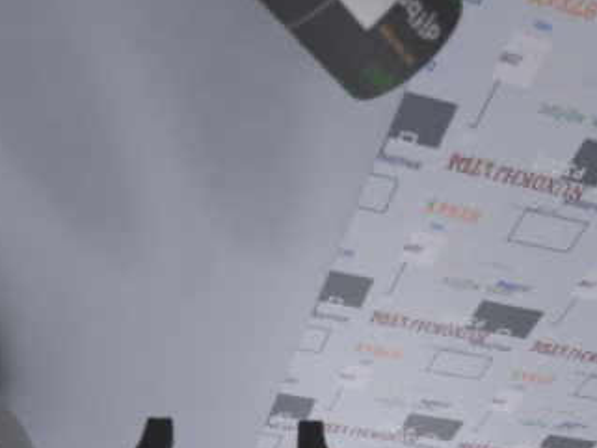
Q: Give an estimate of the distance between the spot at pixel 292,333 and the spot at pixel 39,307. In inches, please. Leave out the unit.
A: 2.8
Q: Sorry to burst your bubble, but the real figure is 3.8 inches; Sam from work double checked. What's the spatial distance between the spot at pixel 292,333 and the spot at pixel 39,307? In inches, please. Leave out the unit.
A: 3.8
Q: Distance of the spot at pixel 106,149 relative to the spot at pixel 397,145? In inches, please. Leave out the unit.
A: 3.6
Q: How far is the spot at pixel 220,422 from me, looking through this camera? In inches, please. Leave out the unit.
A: 10.3
